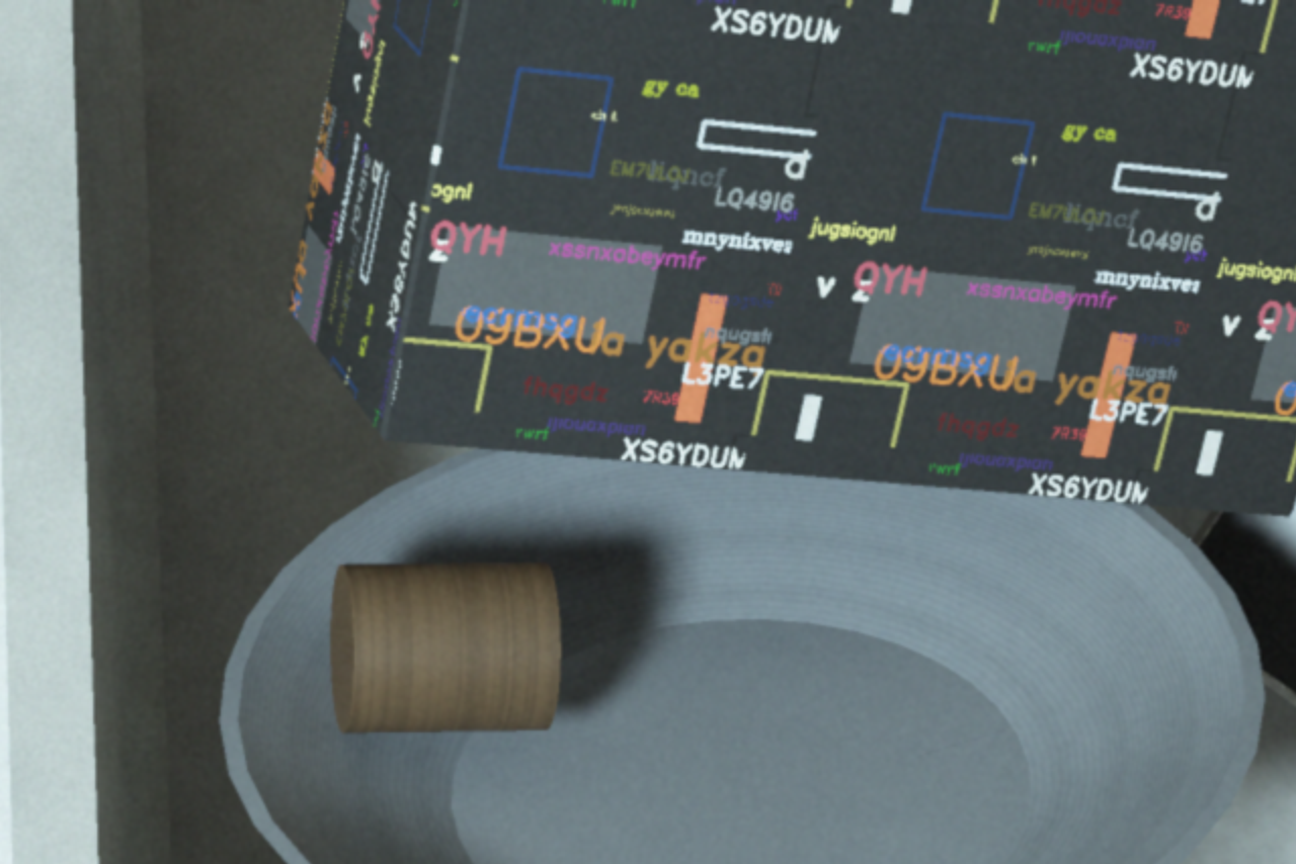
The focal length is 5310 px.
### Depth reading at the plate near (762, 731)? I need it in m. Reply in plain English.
Roughly 0.885 m.

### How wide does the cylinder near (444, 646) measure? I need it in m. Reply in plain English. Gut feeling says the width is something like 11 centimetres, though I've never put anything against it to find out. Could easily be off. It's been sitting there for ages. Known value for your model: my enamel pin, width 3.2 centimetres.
It measures about 0.037 m.

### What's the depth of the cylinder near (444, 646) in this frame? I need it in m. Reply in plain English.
Depth: 0.858 m.

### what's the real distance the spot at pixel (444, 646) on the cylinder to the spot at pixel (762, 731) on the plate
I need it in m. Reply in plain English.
Looks like 0.062 m.

